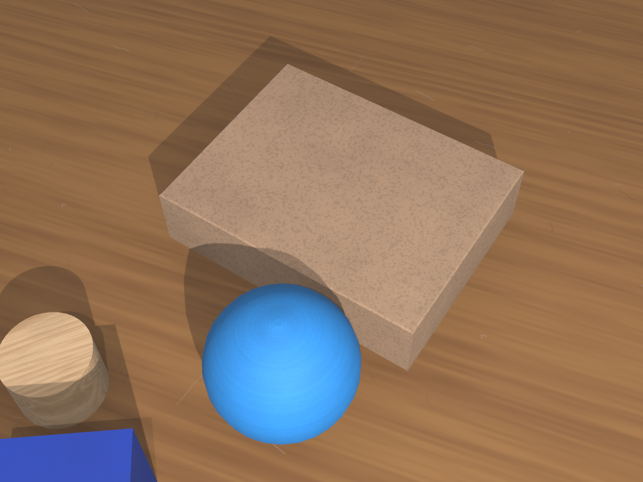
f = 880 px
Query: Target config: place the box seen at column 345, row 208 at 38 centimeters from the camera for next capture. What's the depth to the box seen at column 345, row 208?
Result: The depth of the box seen at column 345, row 208 is 41 centimeters.
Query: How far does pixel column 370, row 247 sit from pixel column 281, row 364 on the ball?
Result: The 3D distance between pixel column 281, row 364 on the ball and pixel column 370, row 247 comes to 9 centimeters.
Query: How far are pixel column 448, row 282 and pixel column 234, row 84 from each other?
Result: Pixel column 448, row 282 and pixel column 234, row 84 are 20 centimeters apart.
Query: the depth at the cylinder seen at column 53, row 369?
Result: Measured from the camera, the cylinder seen at column 53, row 369 is 37 centimeters away.
